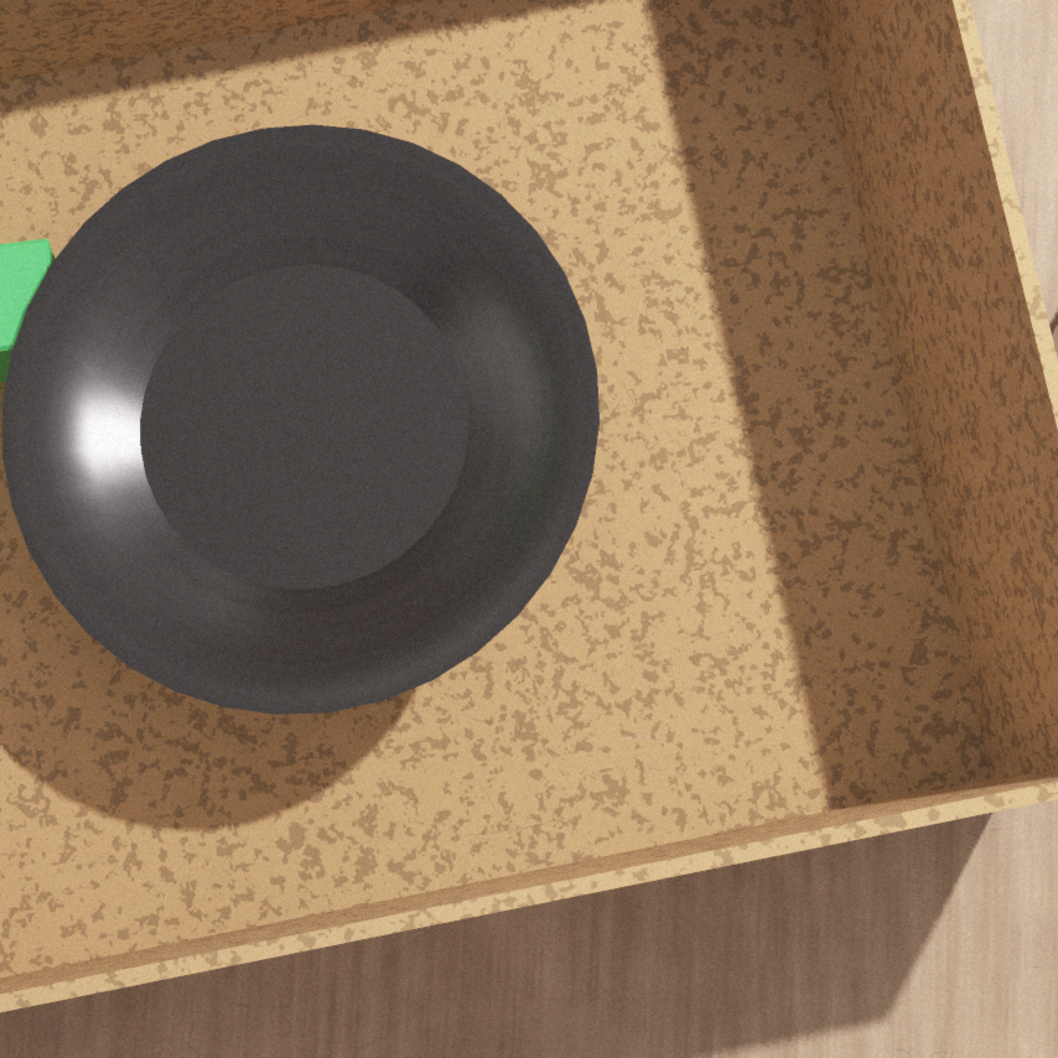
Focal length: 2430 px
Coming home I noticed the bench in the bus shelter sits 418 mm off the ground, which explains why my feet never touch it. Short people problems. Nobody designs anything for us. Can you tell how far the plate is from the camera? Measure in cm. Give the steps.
Physical size ~ 15.7 cm
Edge pixels: (3, 419), (598, 419)
Apparent size = 598 - 3 = 595 px
Distance from the camera = focal length * physical size / apparent size = 2430 * 15.7 / 595 = 64.1 cm
